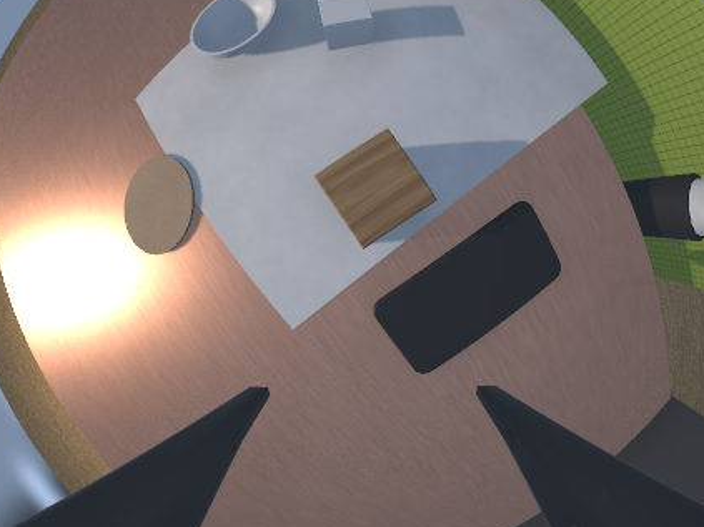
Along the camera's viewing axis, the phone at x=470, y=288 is 0.218 m out.
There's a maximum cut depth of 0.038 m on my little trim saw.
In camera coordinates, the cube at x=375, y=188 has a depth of 0.168 m.
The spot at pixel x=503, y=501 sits 0.256 m from the camera.
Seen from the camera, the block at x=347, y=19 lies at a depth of 0.168 m.
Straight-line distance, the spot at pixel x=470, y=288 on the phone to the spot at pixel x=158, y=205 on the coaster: 0.282 m.
